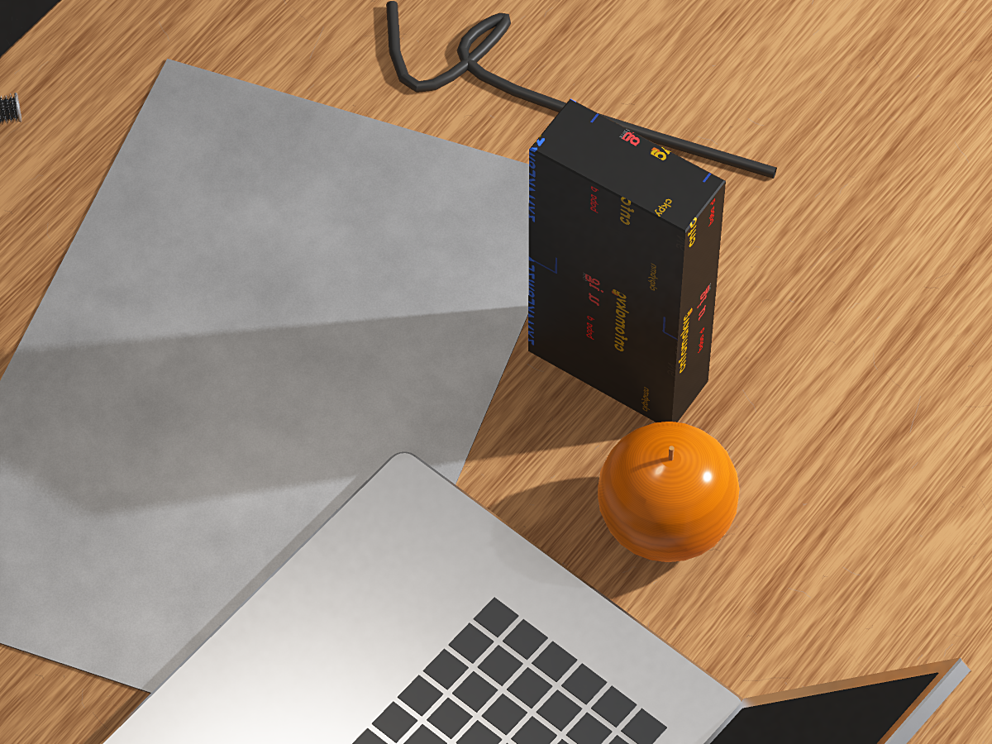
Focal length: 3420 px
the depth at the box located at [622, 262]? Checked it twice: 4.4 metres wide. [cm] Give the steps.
4.4 metres can't be right, so I'll go by the picture.
Actual size ≈ 9.8 cm
Edges: (528, 253), (717, 270)
Size in pixels = sqrt((717 - 528)^2 + (270 - 253)^2) = 190 px
Depth = focal length * actual size / size in pixels = 3420 * 9.8 / 190 = 176.4 cm
